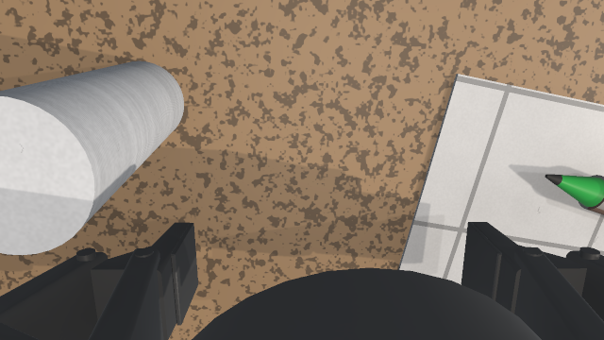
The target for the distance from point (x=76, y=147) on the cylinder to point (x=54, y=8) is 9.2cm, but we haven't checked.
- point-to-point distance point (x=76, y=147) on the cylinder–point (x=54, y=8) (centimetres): 8.3
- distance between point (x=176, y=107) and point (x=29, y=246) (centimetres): 6.5
